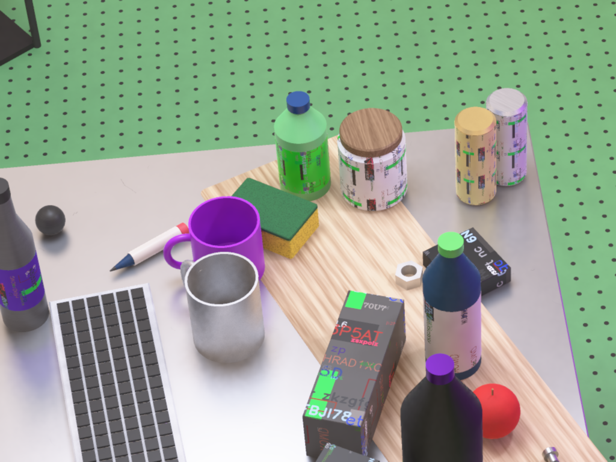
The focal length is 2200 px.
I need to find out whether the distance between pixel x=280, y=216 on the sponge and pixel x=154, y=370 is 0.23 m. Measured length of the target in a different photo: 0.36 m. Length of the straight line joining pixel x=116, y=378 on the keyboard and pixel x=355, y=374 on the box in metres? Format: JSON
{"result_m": 0.31}

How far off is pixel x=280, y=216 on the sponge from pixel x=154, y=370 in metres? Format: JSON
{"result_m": 0.28}

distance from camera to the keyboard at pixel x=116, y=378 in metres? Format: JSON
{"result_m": 2.7}

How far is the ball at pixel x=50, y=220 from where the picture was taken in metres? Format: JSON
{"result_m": 2.88}

